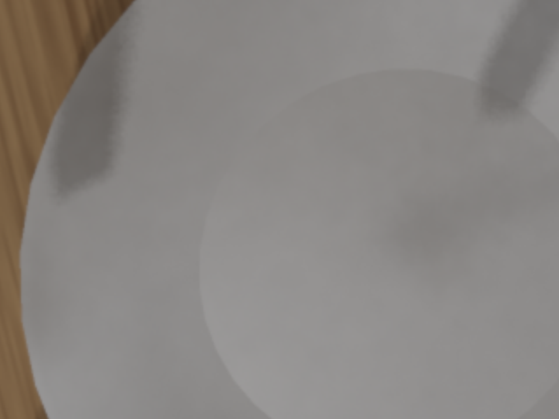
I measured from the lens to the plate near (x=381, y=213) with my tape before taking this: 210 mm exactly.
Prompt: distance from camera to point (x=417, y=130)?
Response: 205 mm

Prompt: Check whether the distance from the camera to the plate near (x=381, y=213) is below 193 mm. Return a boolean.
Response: False

